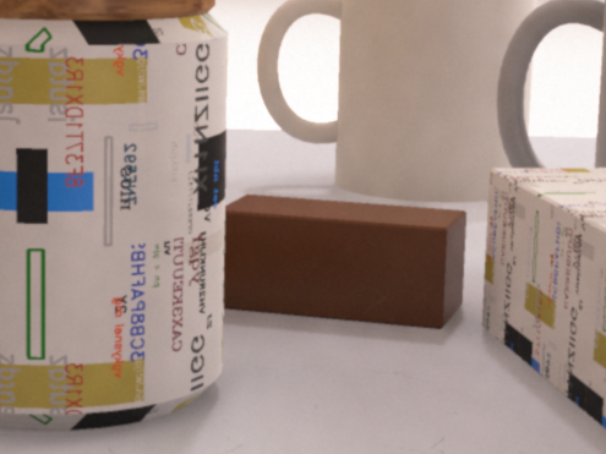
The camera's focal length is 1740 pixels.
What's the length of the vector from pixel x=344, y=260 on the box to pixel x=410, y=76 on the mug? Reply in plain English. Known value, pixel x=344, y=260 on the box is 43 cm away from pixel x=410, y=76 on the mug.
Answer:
The straight-line distance between pixel x=344, y=260 on the box and pixel x=410, y=76 on the mug is 43 cm.
